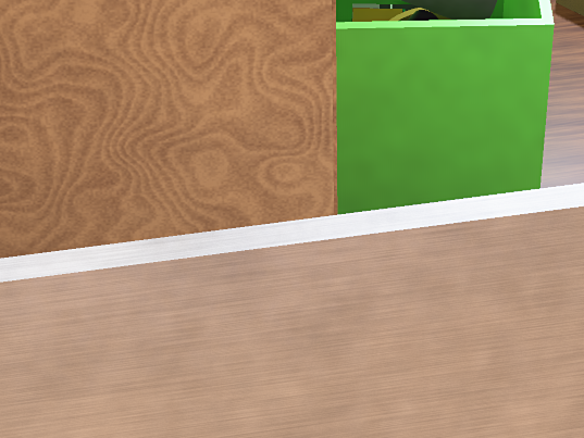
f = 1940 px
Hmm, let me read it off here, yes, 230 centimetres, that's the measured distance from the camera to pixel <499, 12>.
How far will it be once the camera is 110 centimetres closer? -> 120 centimetres.
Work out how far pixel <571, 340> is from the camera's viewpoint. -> 138.2 centimetres.
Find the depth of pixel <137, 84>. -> 152.5 centimetres.
